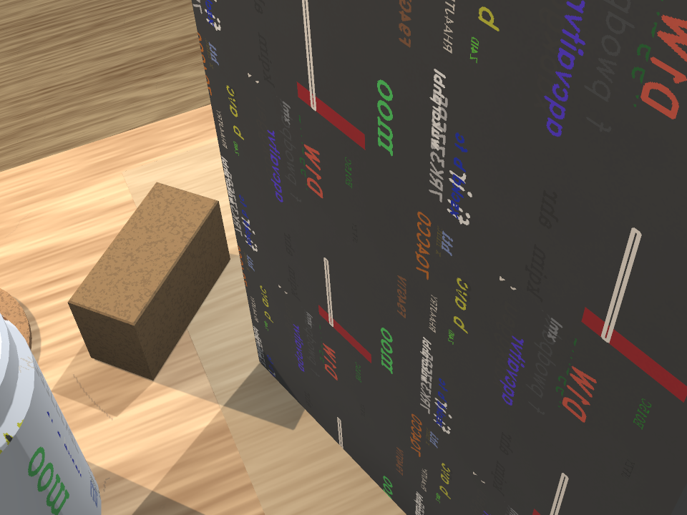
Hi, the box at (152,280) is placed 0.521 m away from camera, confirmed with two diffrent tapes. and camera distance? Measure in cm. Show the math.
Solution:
Distance from the camera ≈ 52.1 cm (as stated)
So the depth is 52.1 cm.
